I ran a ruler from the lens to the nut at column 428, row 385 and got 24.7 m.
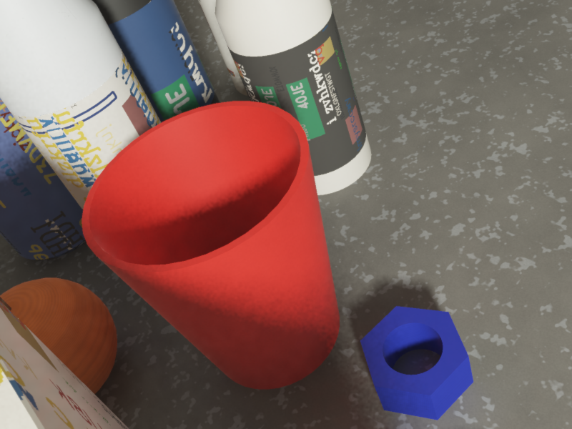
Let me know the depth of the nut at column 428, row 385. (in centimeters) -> Roughly 24.7 centimeters. The 24.7 m figure must have the wrong number or unit.
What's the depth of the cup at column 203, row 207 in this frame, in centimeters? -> 29.9 centimeters.
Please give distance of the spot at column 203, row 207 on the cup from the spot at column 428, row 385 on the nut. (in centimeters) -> 12.7 centimeters.
